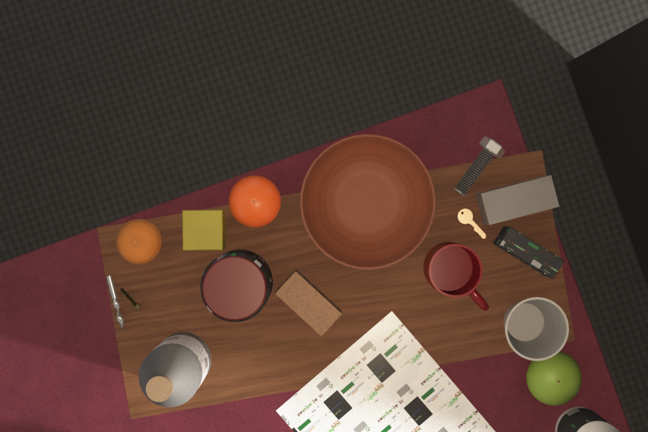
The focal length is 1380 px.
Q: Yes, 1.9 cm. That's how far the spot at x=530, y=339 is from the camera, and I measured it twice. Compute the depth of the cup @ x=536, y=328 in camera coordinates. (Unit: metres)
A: 1.9 m
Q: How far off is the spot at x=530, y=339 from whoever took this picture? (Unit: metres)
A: That 1.9 cm doesn't fit this picture. I'd estimate 1.9 m.
